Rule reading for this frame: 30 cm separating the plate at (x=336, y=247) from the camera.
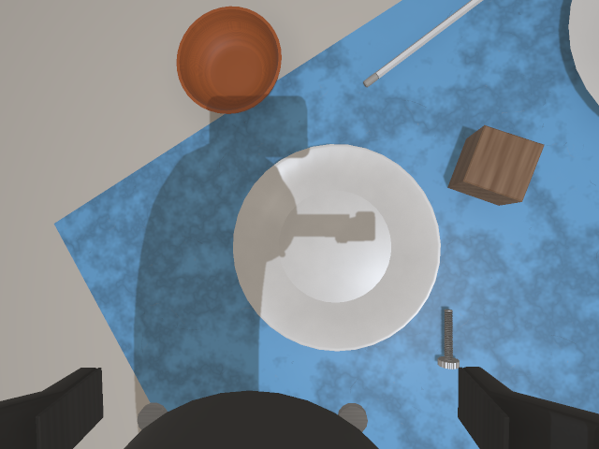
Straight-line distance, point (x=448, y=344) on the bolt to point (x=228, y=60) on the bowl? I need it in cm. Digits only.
28
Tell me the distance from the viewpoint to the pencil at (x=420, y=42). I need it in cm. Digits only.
29.3
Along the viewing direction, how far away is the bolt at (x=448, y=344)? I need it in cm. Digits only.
28.3
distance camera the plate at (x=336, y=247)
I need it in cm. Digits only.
30
